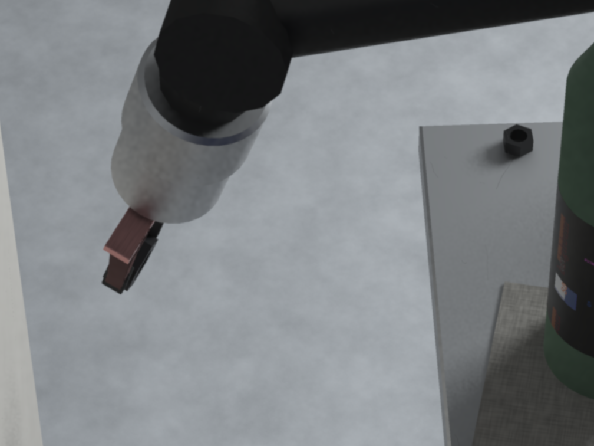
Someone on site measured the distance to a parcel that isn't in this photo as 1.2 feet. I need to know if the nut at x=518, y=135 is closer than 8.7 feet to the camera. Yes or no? yes
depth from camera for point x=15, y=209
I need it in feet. 10
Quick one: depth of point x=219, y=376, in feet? 9.4
